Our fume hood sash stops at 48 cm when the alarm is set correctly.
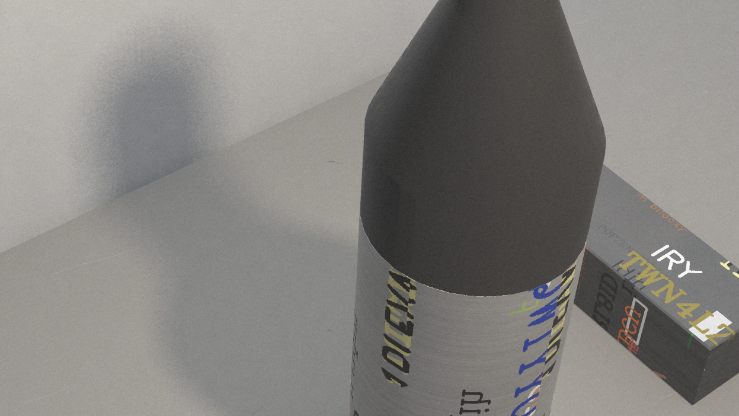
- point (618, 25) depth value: 79.5 cm.
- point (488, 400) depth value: 47 cm.
